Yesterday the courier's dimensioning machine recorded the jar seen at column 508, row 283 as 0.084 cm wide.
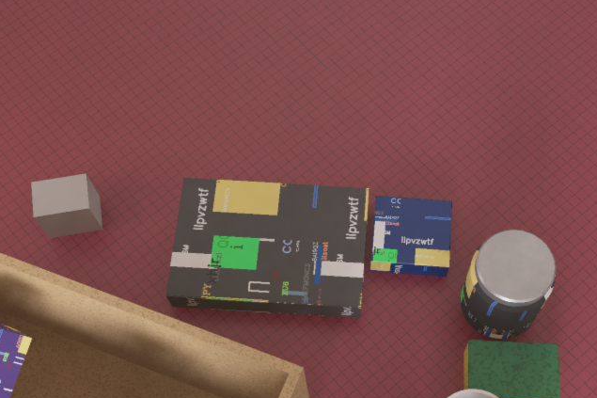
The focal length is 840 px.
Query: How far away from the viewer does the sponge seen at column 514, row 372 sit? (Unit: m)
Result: approximately 0.893 metres
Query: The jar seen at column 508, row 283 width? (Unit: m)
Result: I think there's been a mix-up: it looks like 0.084 metres, not 0.084 cm.
